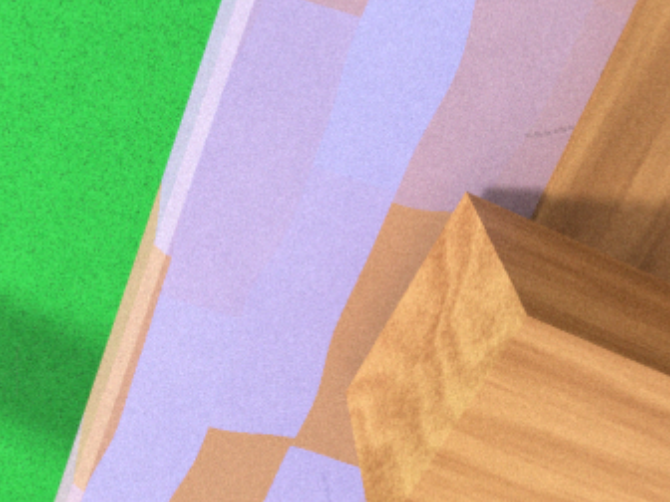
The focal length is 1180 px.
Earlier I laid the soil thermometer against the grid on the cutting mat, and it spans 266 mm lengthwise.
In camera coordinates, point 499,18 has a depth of 163 mm.
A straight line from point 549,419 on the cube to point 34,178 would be 795 mm long.
